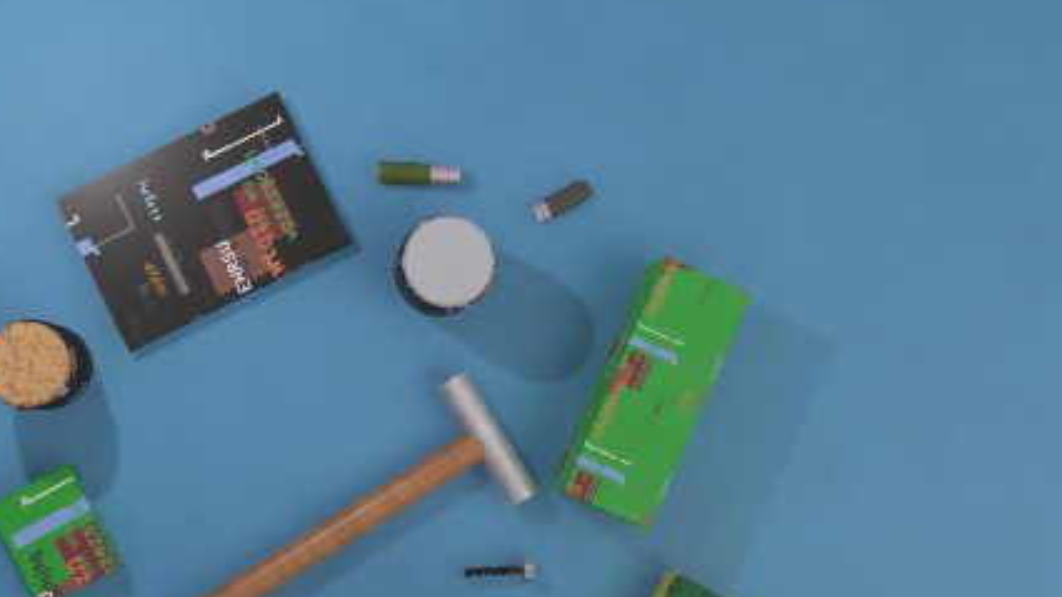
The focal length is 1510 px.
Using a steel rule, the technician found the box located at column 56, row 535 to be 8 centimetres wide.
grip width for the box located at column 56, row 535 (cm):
8
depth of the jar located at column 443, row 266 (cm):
118.7
